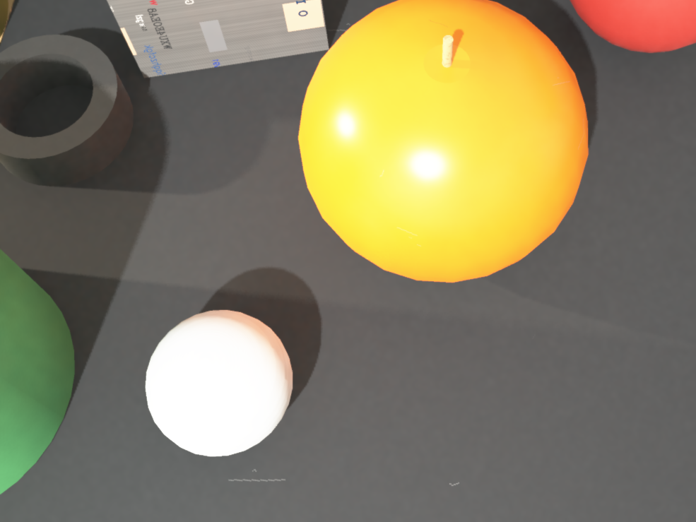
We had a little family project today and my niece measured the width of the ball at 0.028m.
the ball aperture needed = 0.028m
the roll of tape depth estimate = 0.212m
